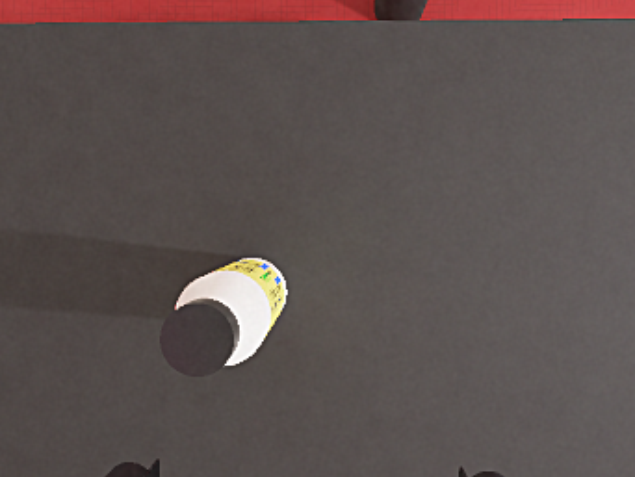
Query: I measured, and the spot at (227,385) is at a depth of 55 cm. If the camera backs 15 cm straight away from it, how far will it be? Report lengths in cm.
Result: 70 cm
